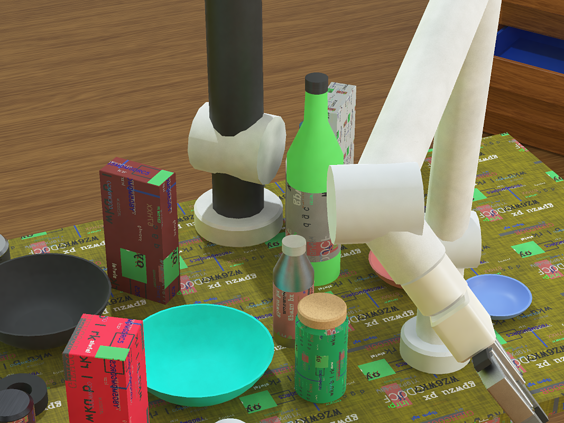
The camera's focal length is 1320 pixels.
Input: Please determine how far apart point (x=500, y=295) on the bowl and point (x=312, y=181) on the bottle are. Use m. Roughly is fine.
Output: 0.3 m.
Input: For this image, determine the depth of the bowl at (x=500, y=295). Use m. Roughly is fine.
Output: 1.8 m.
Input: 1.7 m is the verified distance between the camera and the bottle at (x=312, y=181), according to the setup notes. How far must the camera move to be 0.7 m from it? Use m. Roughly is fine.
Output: 1 m.
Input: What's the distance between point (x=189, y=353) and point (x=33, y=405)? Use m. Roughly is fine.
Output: 0.3 m.
